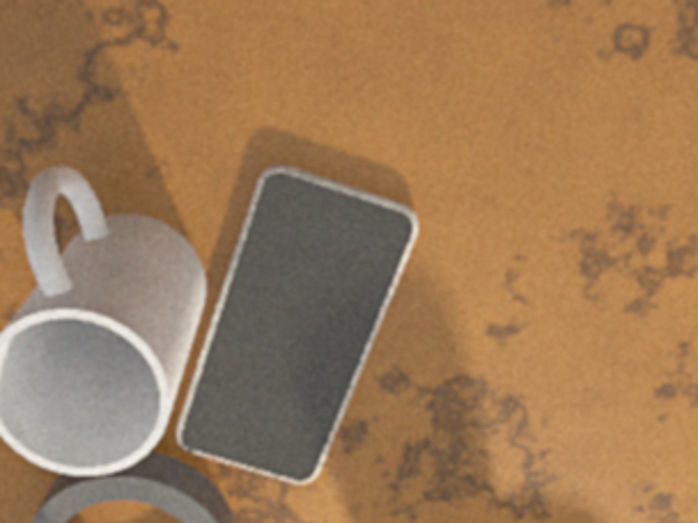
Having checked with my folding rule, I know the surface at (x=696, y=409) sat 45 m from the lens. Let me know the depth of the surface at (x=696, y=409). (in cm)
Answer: Roughly 44.6 centimetres. The 45 m figure must have the wrong number or unit.
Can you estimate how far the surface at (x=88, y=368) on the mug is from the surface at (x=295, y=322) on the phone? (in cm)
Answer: 9.3 centimetres.
